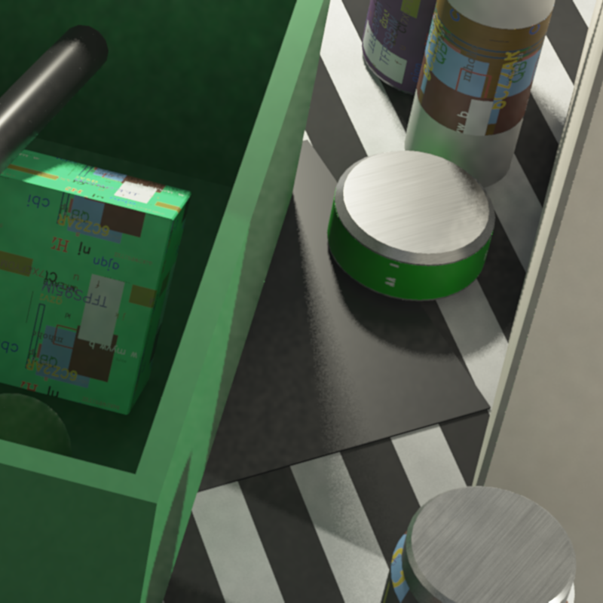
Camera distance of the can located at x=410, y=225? I'd estimate 1.46 meters.
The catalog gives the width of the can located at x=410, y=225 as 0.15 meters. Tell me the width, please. 0.15 meters
